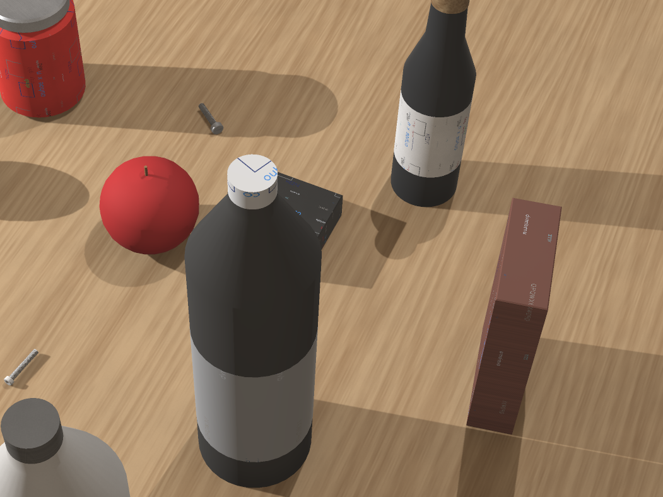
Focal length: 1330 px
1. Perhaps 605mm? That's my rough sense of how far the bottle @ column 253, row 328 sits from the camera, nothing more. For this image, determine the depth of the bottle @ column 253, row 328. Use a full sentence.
The range from the camera to the bottle @ column 253, row 328 is 841mm.
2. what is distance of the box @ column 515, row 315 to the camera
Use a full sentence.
The scene depth at the box @ column 515, row 315 is 925mm.
